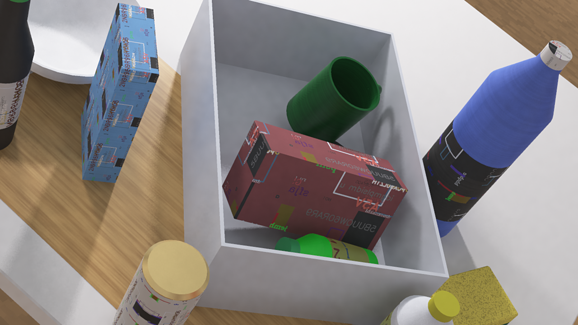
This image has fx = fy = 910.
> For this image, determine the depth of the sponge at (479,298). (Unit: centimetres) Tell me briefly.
110.8 centimeters, roughly.
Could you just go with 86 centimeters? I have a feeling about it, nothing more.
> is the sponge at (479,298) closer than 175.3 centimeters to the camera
Yes.
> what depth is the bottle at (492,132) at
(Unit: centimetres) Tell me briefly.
103 centimeters.
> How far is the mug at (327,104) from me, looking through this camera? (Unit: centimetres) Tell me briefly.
It's about 109.7 centimeters away.
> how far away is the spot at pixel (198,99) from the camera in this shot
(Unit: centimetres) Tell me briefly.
It's roughly 107.7 centimeters from the lens.
